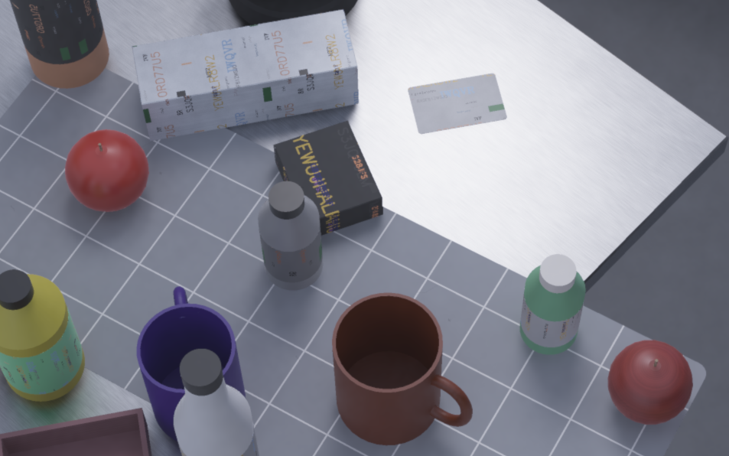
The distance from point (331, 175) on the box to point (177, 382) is 0.23 m.
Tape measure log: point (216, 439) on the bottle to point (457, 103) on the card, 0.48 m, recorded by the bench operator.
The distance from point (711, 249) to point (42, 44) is 1.34 m.
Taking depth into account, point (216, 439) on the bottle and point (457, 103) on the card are 0.48 m apart.
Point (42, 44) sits 1.63 m from the camera.
